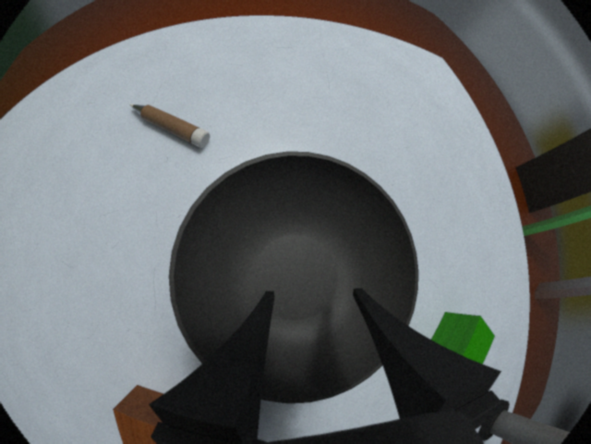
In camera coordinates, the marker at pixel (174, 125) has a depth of 14 centimetres.
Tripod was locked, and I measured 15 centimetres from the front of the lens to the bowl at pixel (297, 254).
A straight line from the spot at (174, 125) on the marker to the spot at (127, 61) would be 18 centimetres long.
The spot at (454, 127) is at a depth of 24 centimetres.
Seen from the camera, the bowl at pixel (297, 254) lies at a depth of 15 centimetres.
